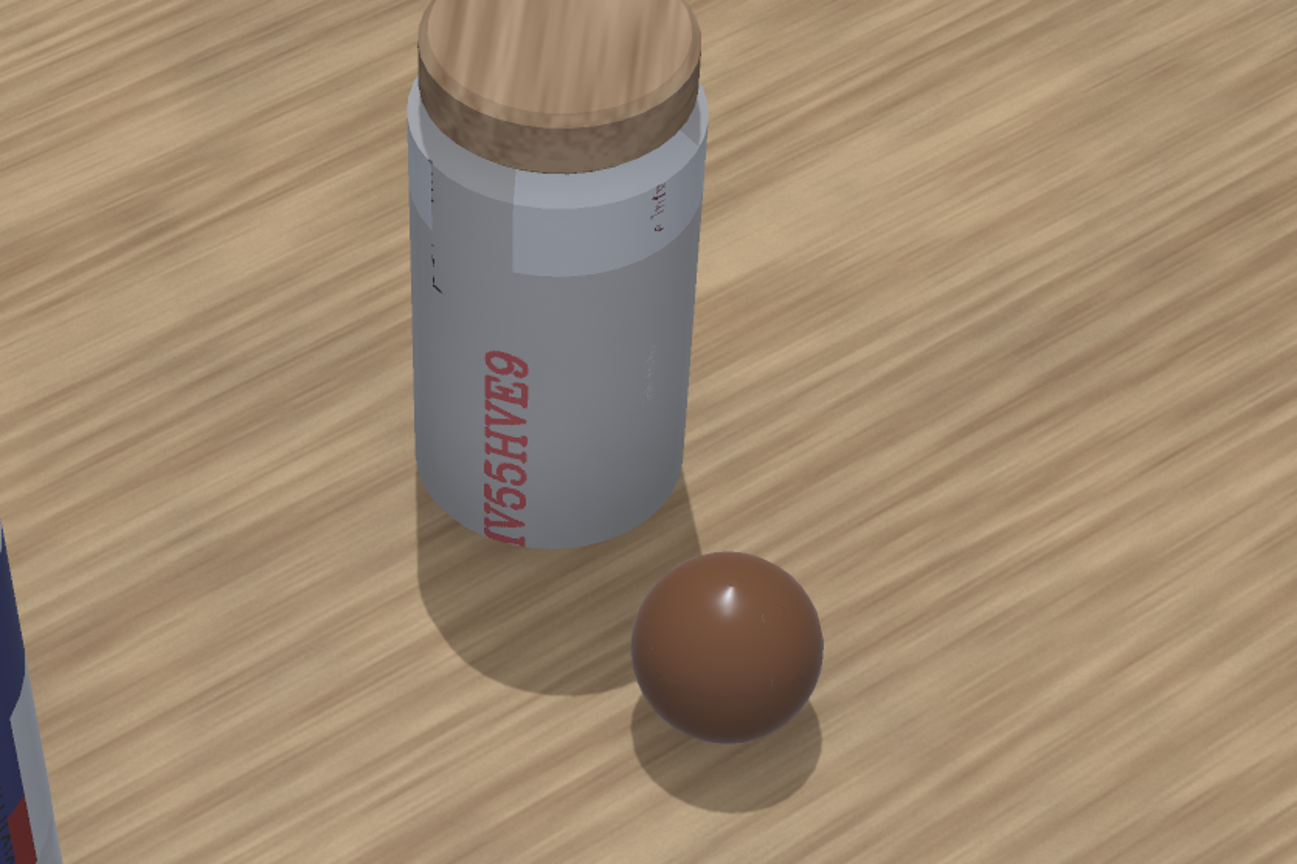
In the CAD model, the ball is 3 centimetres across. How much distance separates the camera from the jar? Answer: 44.5 centimetres.
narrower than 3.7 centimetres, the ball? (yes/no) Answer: Yes.
